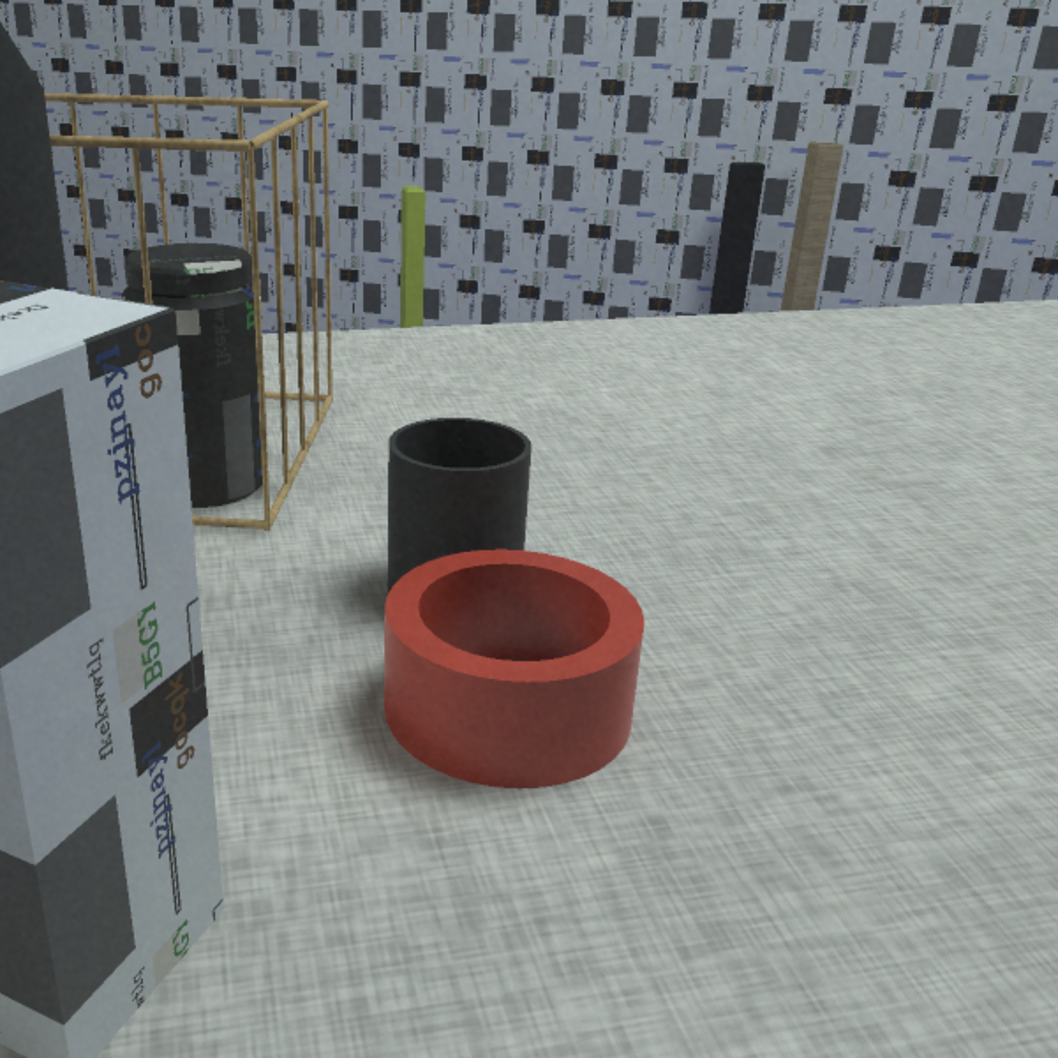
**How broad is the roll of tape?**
9.6 centimeters.

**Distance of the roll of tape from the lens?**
39.4 centimeters.

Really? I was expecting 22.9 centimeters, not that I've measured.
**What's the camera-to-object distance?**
39.4 centimeters.

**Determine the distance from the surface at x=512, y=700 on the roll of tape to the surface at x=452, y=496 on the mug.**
12.4 centimeters.

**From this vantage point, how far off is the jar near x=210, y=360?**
58.6 centimeters.

